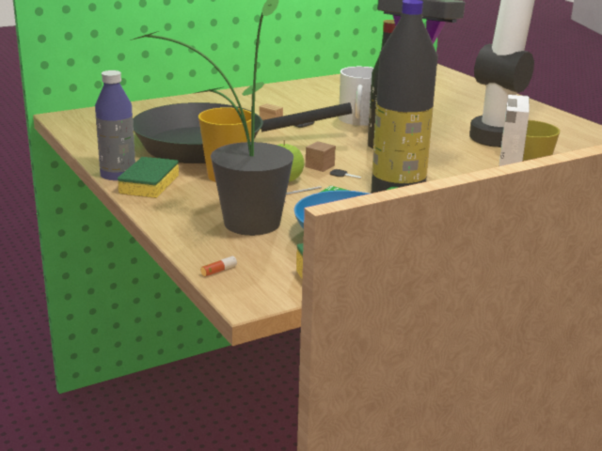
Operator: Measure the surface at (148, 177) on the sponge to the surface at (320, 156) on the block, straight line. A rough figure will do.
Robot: about 30 cm
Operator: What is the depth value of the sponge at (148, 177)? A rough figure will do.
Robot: about 139 cm
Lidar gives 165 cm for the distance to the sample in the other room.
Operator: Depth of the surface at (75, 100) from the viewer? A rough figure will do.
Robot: about 178 cm
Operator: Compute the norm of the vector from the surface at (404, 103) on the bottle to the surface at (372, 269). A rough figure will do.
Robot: about 52 cm
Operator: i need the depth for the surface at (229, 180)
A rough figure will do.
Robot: about 123 cm
